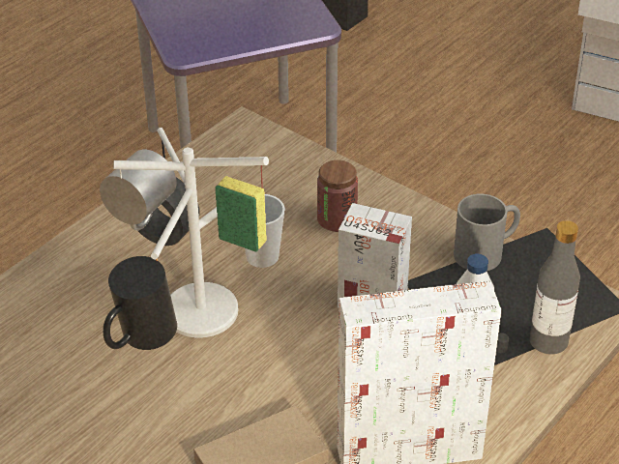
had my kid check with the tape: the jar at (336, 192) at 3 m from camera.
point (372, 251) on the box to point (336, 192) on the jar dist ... 0.29 m
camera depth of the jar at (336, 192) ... 3 m
